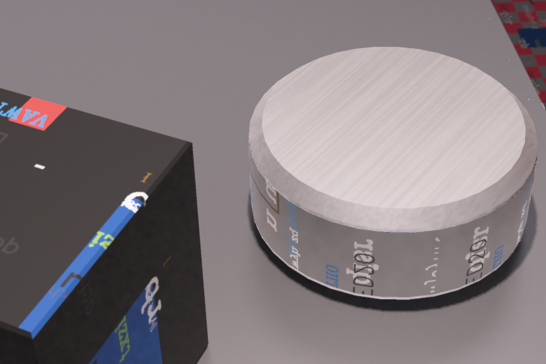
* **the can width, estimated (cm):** 8.1
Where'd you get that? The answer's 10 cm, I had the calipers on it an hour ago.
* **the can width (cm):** 10
